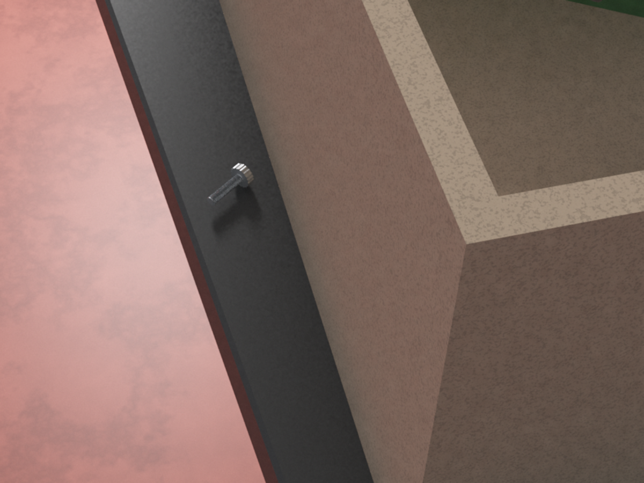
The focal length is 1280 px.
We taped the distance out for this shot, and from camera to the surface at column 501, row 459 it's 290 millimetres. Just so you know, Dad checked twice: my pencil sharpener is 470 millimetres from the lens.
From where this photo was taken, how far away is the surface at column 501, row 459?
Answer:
290 millimetres
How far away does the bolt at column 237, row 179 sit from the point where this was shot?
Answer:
407 millimetres
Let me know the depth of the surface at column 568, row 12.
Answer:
468 millimetres
